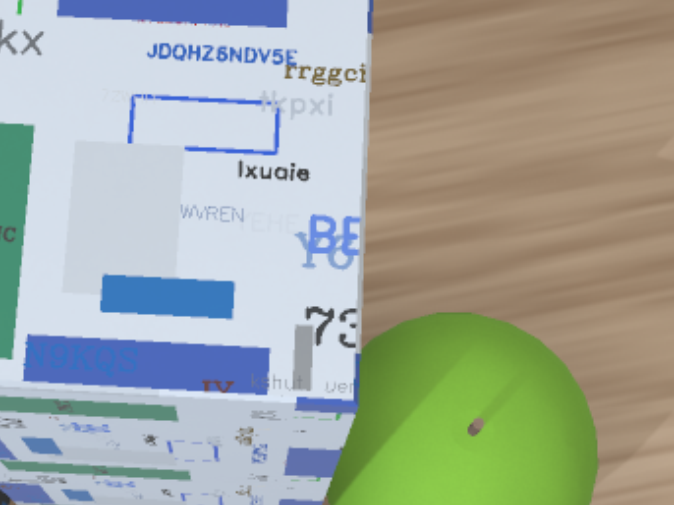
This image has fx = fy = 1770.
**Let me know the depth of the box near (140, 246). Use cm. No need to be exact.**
26 cm

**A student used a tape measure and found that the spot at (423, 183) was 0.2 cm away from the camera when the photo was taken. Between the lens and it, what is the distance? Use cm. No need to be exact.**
Roughly 48 cm. The 0.2 cm figure must have the wrong number or unit.

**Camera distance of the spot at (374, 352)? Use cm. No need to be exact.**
42 cm

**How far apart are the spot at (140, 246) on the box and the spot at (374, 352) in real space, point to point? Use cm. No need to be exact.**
17 cm

